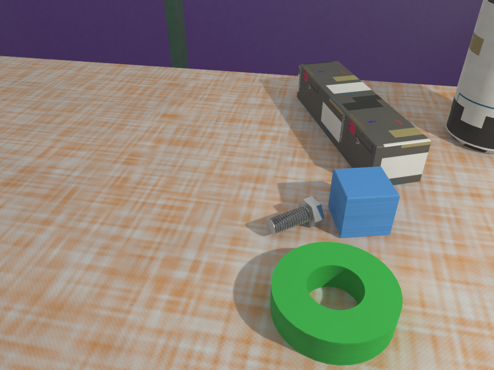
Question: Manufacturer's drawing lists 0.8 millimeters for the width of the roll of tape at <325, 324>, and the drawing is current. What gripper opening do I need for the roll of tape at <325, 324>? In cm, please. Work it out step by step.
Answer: 0.8 millimeters can't be right, so I'll go by the picture.
Distance from the camera ≈ 22.3 cm
Endpoints: (271, 282), (397, 324)
Apparent span = sqrt((397 - 271)^2 + (324 - 282)^2) = 133 px
Focal length ≈ 420 px
Actual span = distance from the camera * apparent span / focal length = 22.3 * 133 / 420 = 7.1 cm
